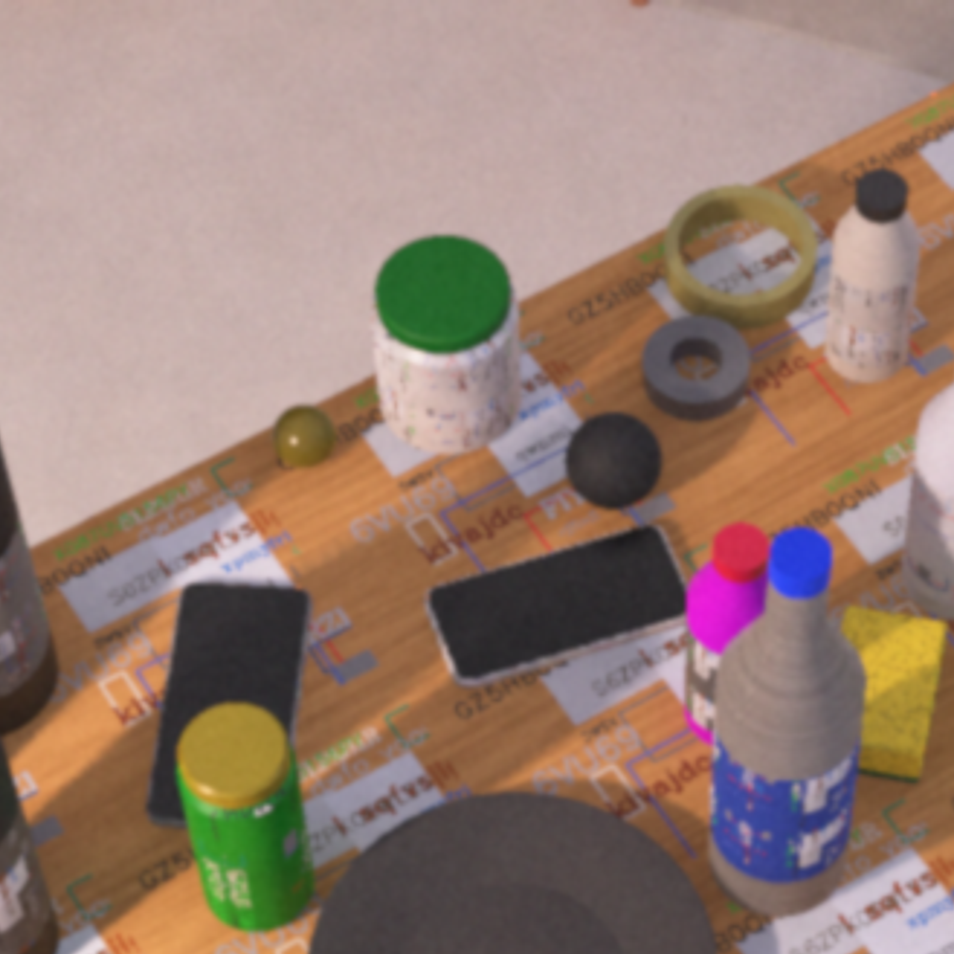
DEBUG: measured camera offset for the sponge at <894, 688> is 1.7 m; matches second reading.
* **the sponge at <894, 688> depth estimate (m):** 1.7
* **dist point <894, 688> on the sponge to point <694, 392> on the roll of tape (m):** 0.2
